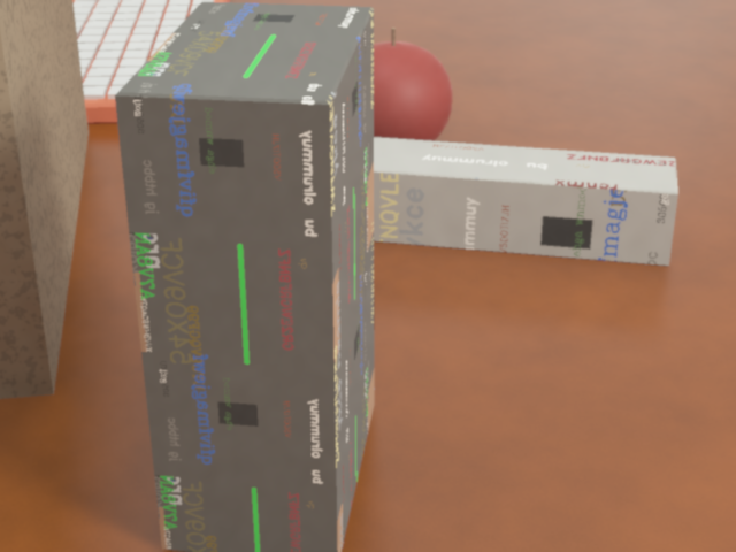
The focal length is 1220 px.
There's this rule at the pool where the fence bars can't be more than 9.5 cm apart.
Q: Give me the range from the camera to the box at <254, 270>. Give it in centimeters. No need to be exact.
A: Around 36 cm.
